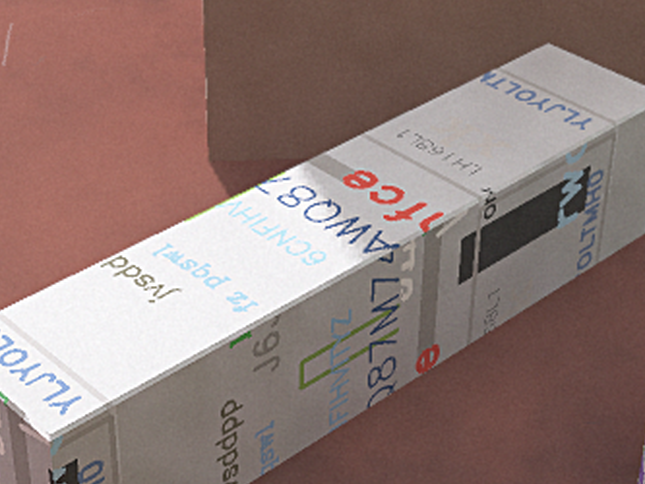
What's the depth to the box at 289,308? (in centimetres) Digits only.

32

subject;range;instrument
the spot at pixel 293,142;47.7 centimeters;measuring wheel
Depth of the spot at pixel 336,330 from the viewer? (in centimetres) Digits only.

35.8

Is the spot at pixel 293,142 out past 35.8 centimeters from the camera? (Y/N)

Y.

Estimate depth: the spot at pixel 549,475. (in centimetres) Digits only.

36.6

